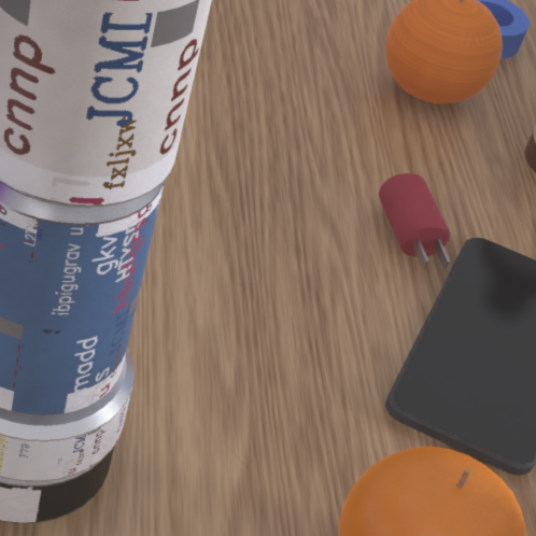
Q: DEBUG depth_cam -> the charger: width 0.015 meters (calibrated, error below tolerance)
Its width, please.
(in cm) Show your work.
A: True size = 1.5 cm, as given
Answer: 1.5 cm
